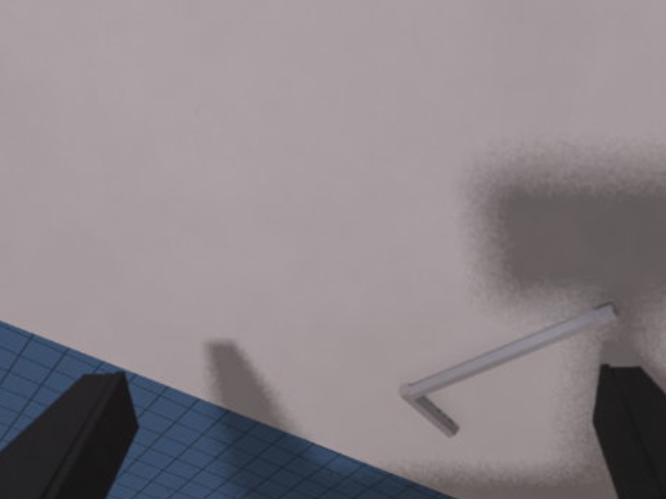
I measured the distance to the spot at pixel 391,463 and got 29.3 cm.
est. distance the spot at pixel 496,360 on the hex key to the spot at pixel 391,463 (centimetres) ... 8.5
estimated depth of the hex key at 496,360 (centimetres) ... 23.3
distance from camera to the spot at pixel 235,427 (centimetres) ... 28.9
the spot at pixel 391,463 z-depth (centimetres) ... 29.3
